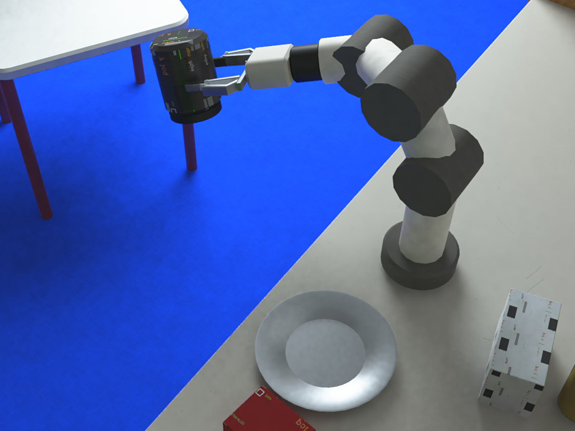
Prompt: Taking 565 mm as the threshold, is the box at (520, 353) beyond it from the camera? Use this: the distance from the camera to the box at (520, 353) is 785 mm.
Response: Yes.

